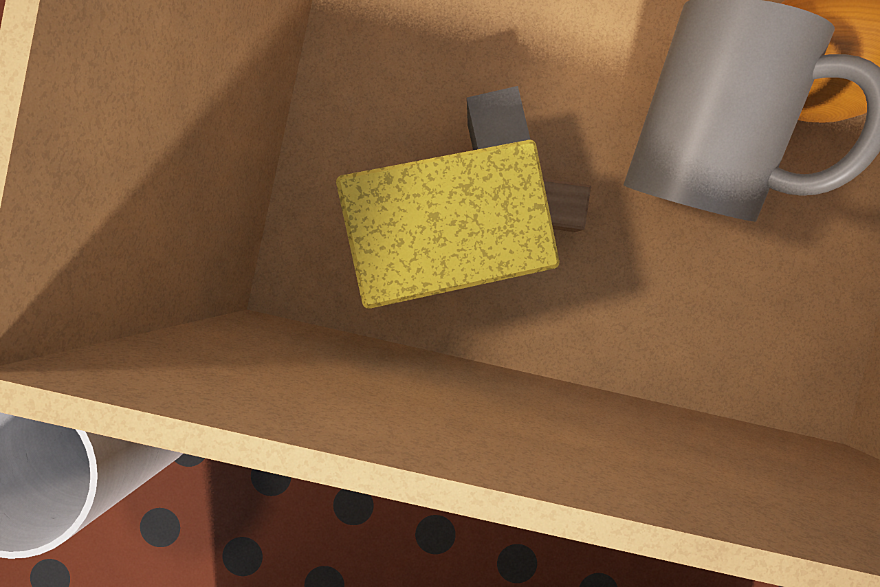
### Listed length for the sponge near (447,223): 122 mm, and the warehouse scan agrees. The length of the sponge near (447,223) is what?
122 mm

